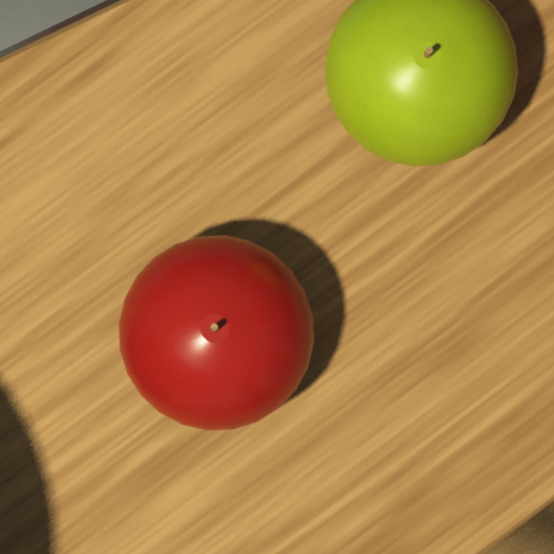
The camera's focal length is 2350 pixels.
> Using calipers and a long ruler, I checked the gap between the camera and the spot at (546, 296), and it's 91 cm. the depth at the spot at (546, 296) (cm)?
91 cm
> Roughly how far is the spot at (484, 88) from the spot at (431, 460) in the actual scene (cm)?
about 14.9 cm
